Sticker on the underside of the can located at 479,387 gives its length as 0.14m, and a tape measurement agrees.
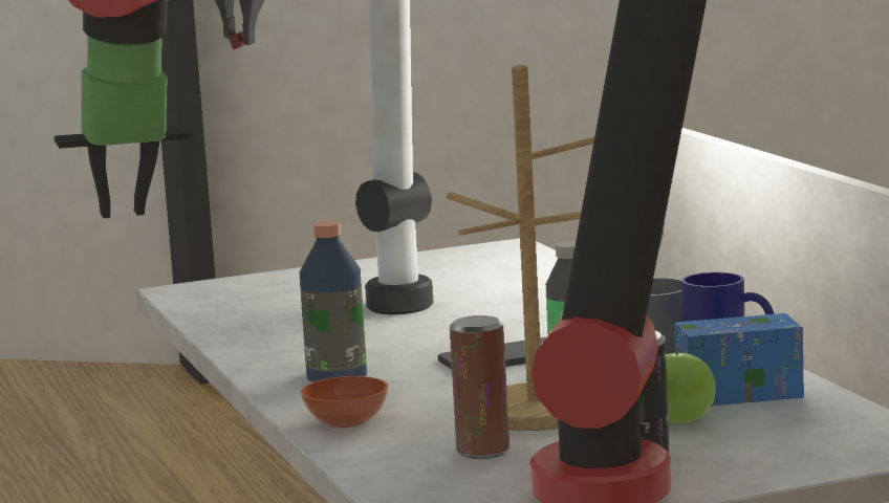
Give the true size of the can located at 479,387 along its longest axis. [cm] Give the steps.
True size ≈ 14.0 cm (given)
So the length is 14.0 cm.
